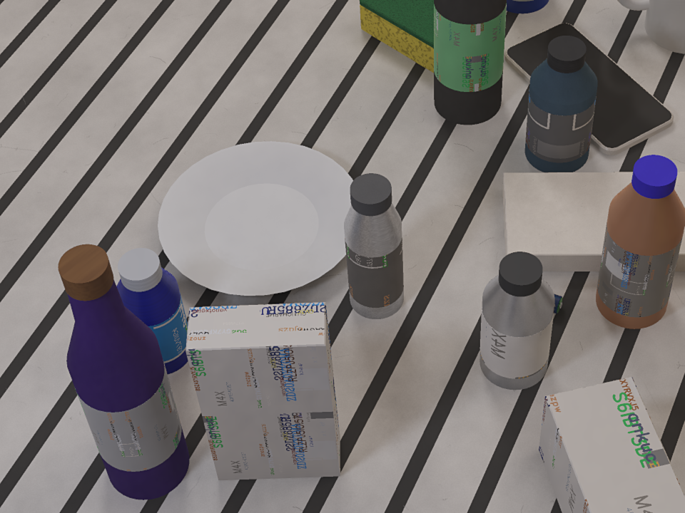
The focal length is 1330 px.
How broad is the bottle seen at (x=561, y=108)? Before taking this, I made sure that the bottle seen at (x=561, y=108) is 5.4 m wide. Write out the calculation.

5.4 m can't be right, so I'll go by the picture.
Distance ≈ 107.7 cm
Endpoints: (528, 101), (595, 107)
Size in the image = sqrt((595 - 528)^2 + (107 - 101)^2) = 67 px
Physical size = distance * size in the image / focal length = 107.7 * 67 / 1330 = 5.4 cm
